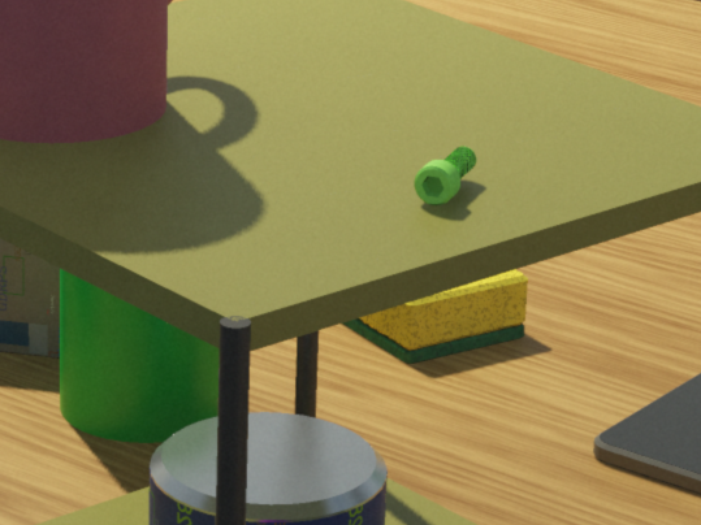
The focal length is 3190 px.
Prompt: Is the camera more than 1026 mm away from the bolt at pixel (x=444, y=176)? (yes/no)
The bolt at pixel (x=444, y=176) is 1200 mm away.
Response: yes

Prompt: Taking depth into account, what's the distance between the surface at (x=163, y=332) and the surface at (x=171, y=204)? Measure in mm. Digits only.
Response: 379

